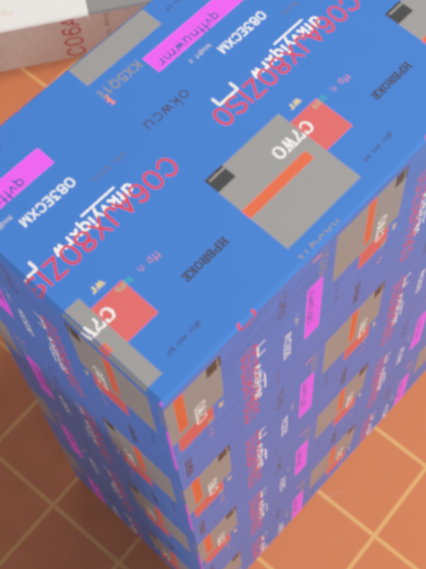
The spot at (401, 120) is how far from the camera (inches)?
9.2 inches

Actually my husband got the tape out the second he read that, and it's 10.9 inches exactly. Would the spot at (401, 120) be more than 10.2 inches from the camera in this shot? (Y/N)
Y

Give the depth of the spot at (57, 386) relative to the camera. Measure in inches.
13.7 inches

